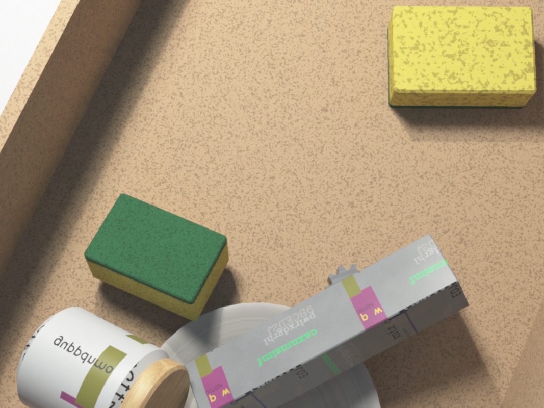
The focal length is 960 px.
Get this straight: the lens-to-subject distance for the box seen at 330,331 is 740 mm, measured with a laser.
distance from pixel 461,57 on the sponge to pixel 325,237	194 mm.
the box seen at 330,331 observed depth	740 mm.
